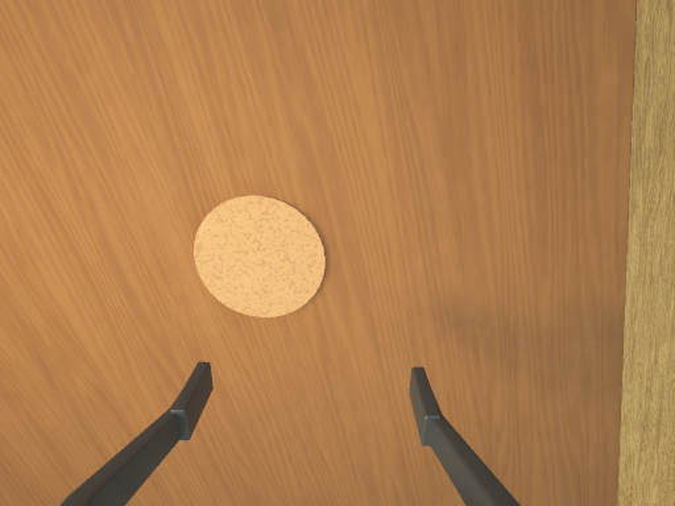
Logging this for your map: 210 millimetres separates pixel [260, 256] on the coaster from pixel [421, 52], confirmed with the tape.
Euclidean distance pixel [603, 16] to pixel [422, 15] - 126 millimetres
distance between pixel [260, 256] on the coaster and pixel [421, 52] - 210 millimetres
